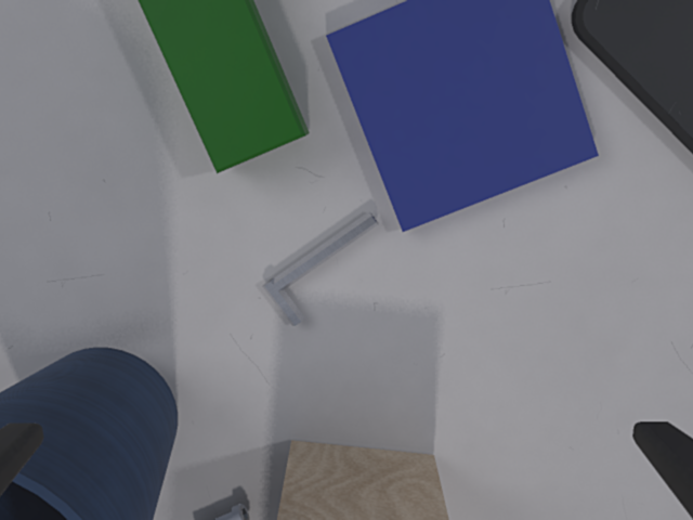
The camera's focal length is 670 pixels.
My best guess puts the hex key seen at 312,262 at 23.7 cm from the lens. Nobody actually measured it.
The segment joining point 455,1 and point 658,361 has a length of 16.3 cm.
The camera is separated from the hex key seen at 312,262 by 25.9 cm.
